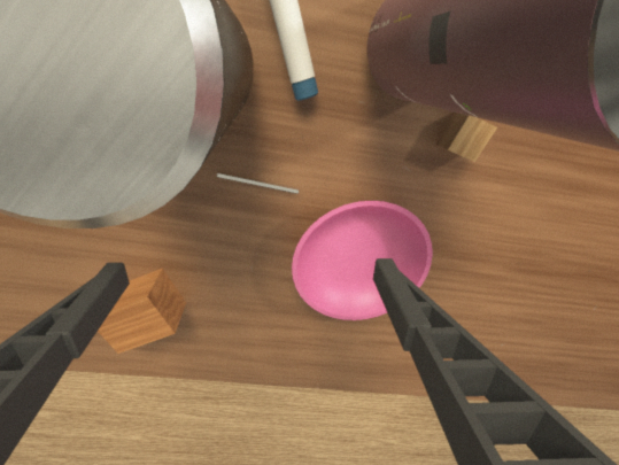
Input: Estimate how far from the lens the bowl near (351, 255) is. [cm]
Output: Approx. 21.5 cm.
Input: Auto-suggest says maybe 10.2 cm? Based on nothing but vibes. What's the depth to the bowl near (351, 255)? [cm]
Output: Approx. 21.5 cm.
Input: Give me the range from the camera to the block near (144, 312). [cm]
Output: Approx. 18.7 cm.
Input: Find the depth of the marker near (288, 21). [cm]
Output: Approx. 14.2 cm.
